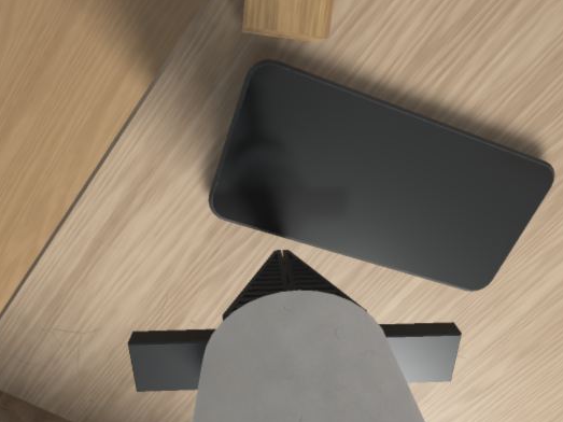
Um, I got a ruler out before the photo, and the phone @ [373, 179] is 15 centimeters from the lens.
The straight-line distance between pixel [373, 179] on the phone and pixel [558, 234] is 9.7 centimeters.
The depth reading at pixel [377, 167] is 14.8 centimeters.
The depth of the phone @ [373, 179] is 15 centimeters.
